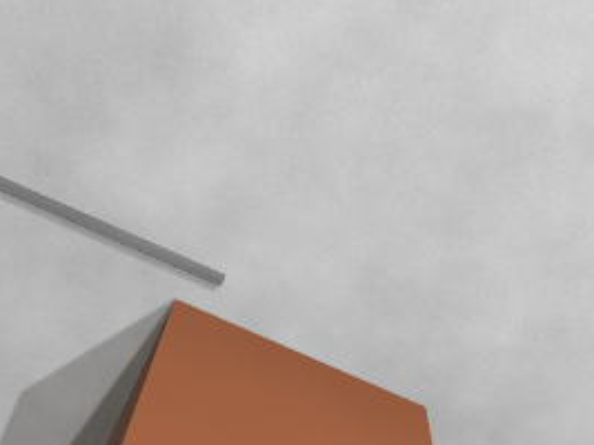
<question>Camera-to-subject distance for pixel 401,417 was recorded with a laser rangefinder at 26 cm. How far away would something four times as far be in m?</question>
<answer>1.04 m</answer>
